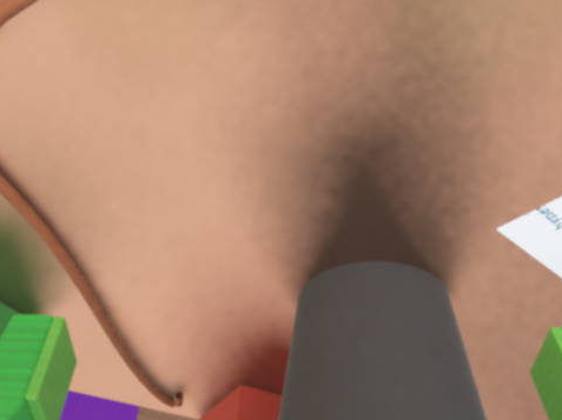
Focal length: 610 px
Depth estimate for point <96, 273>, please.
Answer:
21.9 cm
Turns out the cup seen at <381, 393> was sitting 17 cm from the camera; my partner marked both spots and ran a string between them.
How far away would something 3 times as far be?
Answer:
51 cm
